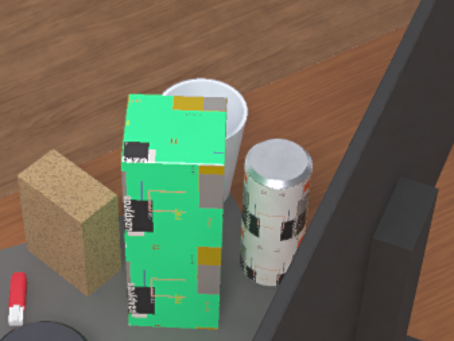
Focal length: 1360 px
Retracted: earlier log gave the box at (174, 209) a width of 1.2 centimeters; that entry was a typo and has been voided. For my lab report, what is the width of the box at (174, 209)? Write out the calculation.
Distance from the camera ≈ 102.4 cm
Opposite edges: (125, 209), (223, 213)
Span in the image = √((223 − 125)² + (213 − 209)²) = 98 px
Actual span = distance from the camera × span in the image ÷ focal length = 102.4 × 98 ÷ 1360 = 7.4 cm
